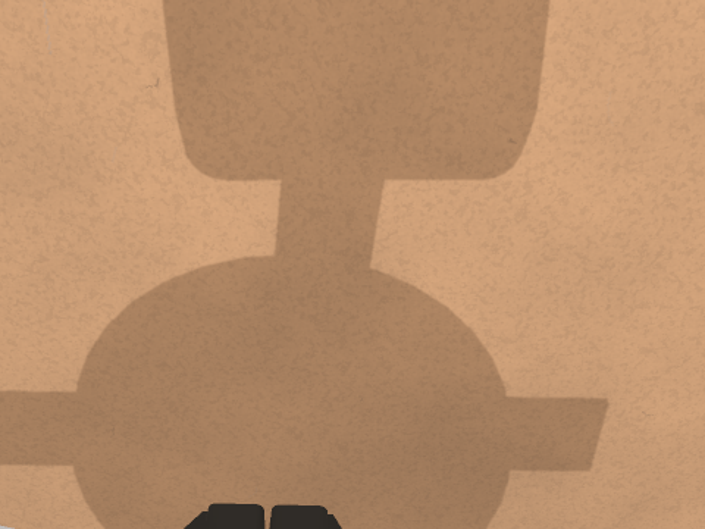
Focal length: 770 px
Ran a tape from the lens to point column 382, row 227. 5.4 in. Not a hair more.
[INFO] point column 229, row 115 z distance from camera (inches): 4.9
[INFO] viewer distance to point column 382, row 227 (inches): 5.4
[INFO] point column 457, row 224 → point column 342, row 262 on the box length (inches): 0.9
